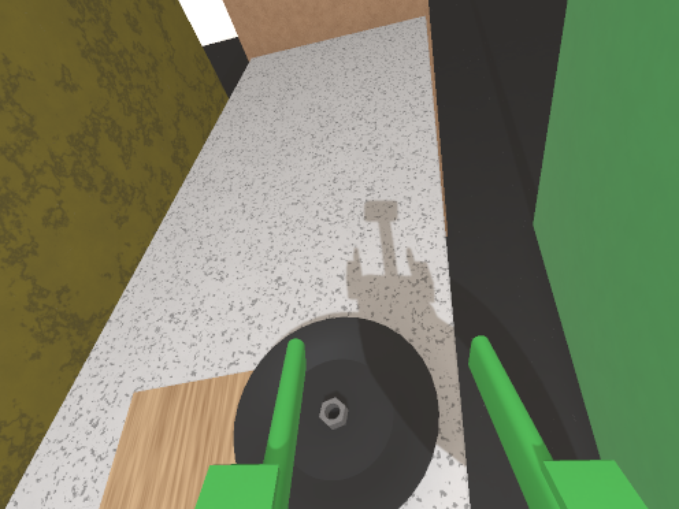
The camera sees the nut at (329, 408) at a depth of 41.3 cm.
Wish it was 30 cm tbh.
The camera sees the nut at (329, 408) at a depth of 41.3 cm.
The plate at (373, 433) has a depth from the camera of 39.1 cm.
